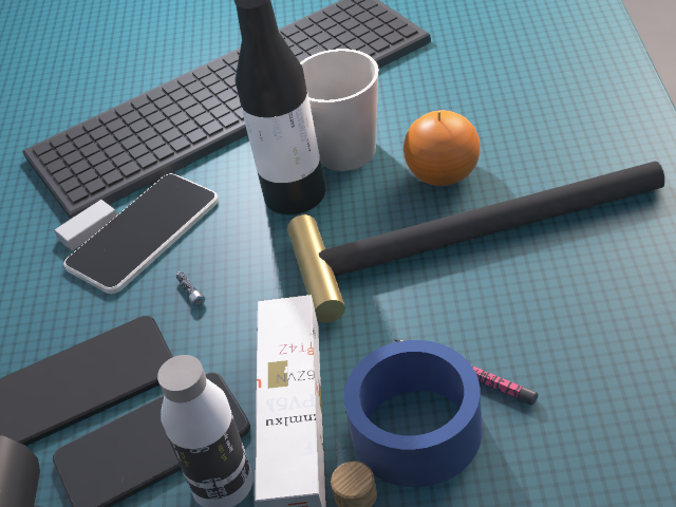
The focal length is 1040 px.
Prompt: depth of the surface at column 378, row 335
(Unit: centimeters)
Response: 85.9 centimeters.

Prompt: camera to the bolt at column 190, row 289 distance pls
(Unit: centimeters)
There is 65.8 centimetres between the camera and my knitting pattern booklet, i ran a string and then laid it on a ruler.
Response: 91.2 centimeters.

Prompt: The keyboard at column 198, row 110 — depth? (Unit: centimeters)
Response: 108.6 centimeters.

